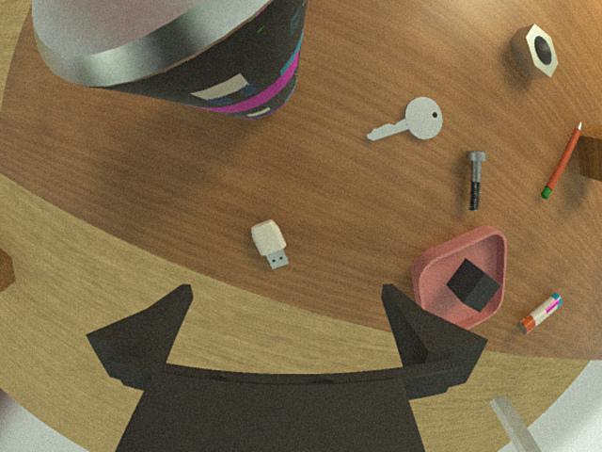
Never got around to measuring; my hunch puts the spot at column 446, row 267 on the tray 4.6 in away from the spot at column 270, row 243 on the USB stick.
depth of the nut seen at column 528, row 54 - 4.6 in
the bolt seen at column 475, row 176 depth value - 6.1 in
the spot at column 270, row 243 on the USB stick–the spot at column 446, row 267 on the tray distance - 5.4 in
